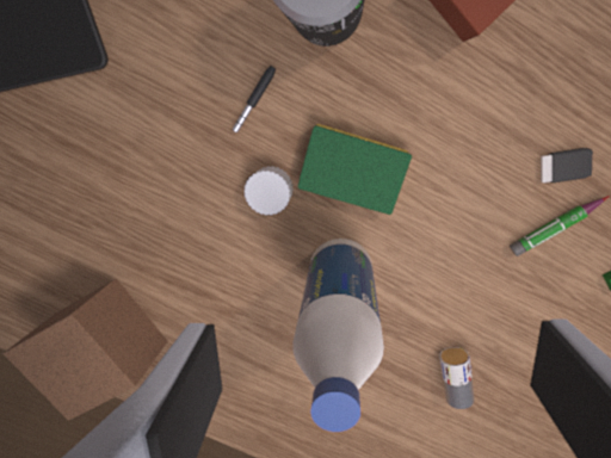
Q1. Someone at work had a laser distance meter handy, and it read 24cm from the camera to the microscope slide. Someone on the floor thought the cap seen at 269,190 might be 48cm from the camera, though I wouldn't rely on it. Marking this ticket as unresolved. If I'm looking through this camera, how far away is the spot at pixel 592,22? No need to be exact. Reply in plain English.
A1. 32cm, roughly.

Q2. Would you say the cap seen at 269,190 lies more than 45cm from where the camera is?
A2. Nope.

